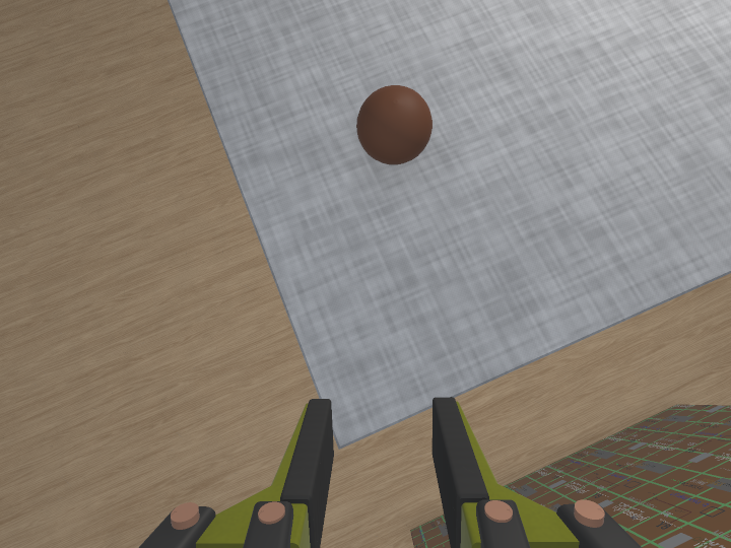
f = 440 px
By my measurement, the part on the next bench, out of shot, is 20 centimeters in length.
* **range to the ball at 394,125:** 35.9 centimeters.
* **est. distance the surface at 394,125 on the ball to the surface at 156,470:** 110.9 centimeters.
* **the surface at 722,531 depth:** 53.3 centimeters.
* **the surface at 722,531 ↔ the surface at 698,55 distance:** 54.5 centimeters.
